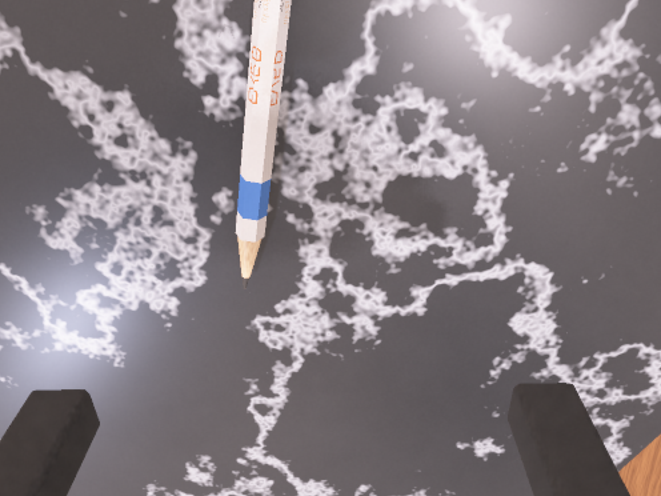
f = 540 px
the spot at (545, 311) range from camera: 7.8 inches
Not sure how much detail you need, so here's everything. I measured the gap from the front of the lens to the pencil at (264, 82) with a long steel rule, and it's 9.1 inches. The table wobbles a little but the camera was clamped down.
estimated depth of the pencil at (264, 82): 9.1 inches
